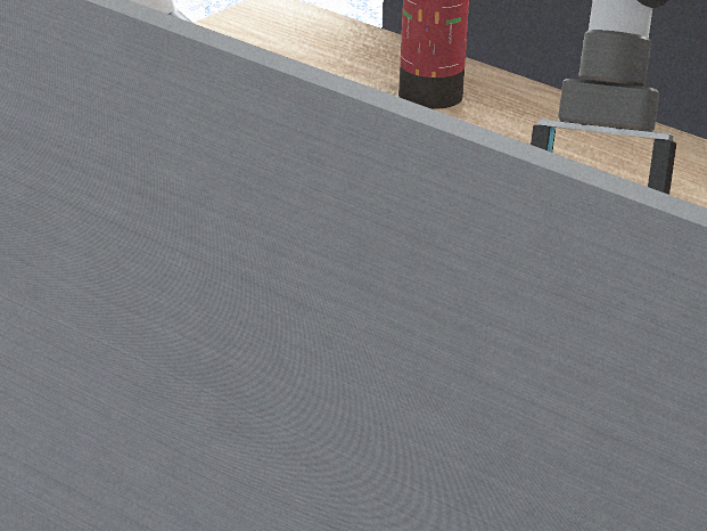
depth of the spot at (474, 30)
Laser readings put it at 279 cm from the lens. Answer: The depth is 279 cm.
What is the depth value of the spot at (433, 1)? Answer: It's 236 cm away.
